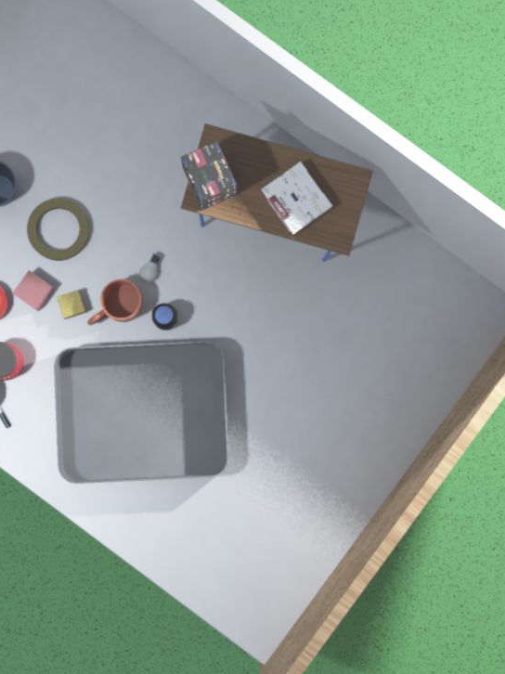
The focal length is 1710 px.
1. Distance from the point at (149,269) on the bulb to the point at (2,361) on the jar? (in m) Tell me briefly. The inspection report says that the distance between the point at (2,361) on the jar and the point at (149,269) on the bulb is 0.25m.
Straight line: 0.25m.
